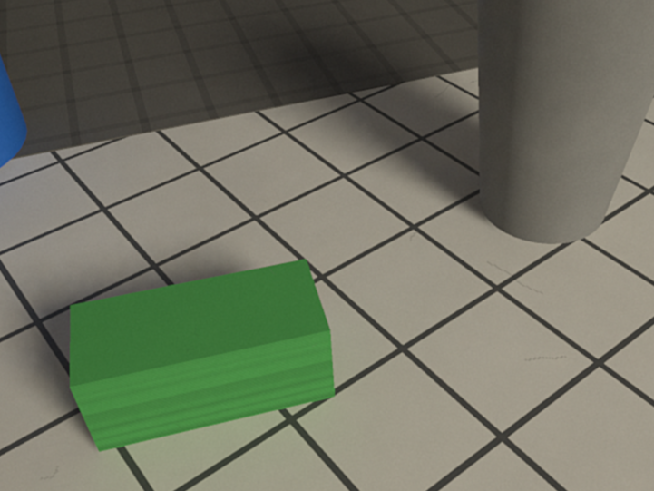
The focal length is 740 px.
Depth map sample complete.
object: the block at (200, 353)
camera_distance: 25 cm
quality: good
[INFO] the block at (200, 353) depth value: 25 cm
